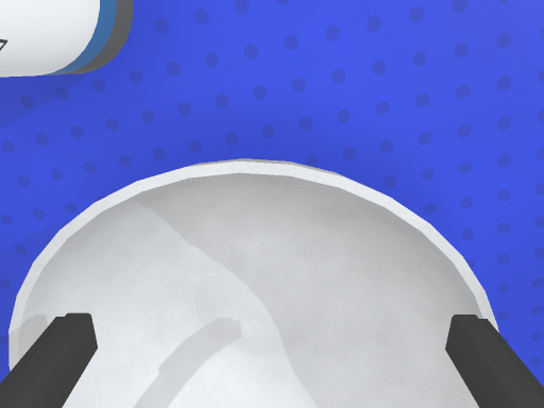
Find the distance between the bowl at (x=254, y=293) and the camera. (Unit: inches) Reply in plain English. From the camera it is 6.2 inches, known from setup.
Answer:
The camera is separated from the bowl at (x=254, y=293) by 6.2 inches.
